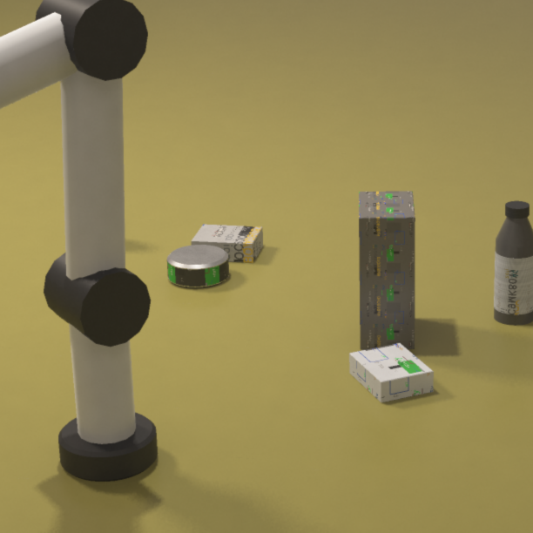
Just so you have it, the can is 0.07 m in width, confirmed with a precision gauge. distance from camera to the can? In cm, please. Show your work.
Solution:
True size = 7.0 cm, as given
Edges: (167, 266), (228, 266)
Size in the image = 228 - 167 = 61 px
Focal length ~ 1520 px
Depth = focal length * true size / size in the image = 1520 * 7.0 / 61 = 174.4 cm
